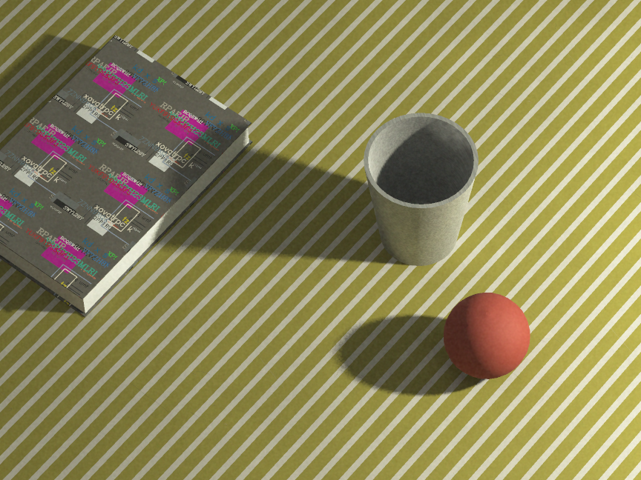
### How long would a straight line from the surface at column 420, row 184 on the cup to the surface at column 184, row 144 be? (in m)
0.16 m.

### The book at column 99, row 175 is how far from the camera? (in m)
2.16 m.

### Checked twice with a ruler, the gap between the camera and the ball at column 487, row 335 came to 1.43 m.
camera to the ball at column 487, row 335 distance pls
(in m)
1.43 m.

